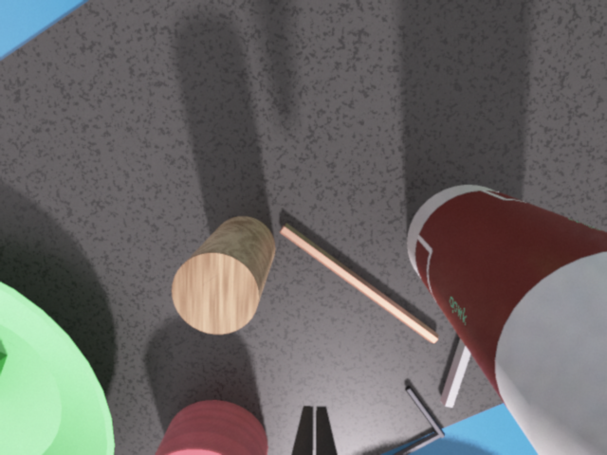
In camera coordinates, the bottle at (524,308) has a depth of 8.1 cm.
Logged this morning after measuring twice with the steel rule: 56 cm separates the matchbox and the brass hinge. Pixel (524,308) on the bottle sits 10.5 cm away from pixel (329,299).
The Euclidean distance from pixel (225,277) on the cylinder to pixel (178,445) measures 9.1 cm.
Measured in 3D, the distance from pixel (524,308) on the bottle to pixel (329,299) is 10.5 cm.
